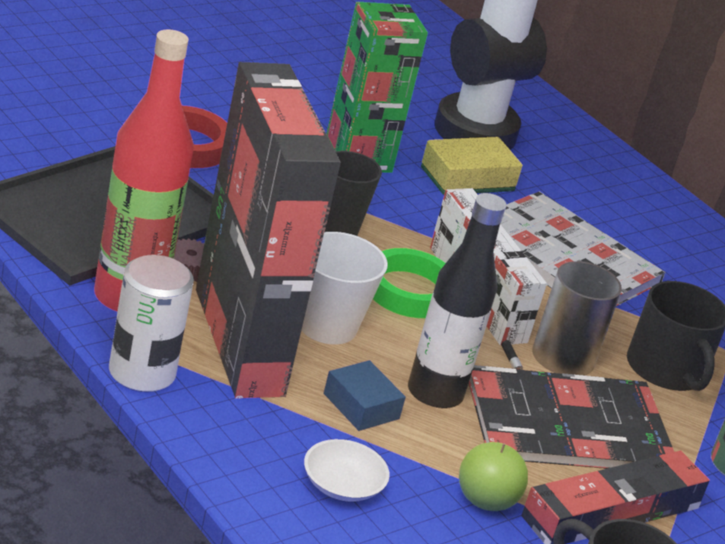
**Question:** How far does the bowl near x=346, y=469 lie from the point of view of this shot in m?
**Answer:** 1.7 metres

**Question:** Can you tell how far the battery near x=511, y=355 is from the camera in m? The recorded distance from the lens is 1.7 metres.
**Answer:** 1.7 metres

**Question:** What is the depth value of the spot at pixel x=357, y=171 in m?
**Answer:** 1.8 metres

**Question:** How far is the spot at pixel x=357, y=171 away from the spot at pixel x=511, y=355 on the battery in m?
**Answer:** 0.3 metres

